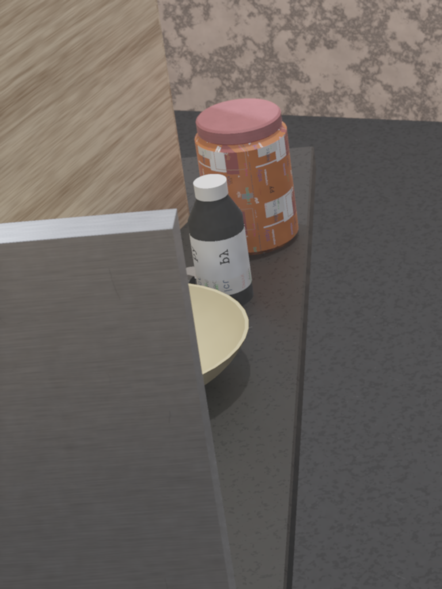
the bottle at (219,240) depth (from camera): 1.55 metres.
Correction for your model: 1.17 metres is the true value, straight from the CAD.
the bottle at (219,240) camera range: 1.17 metres.
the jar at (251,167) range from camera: 1.23 metres.
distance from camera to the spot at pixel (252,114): 1.24 metres.
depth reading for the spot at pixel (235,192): 1.24 metres.
